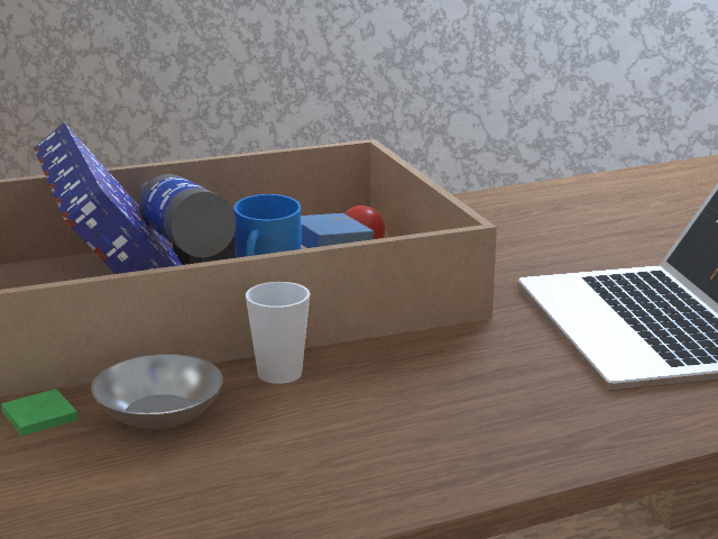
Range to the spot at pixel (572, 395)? approx. 1.31 meters
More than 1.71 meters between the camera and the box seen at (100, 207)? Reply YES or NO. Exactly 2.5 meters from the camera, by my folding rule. YES
